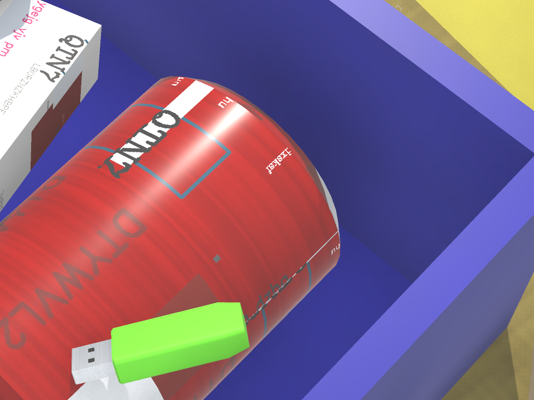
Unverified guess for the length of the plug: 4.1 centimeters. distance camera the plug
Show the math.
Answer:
True size ≈ 4.9 cm
Edges: (71, 367), (245, 324)
Apparent size = √((245 - 71)² + (367 - 324)²) = 179 px
Focal length ≈ 1630 px
Depth = focal length · true size / apparent size = 1630 · 4.9 / 179 = 44.6 cm
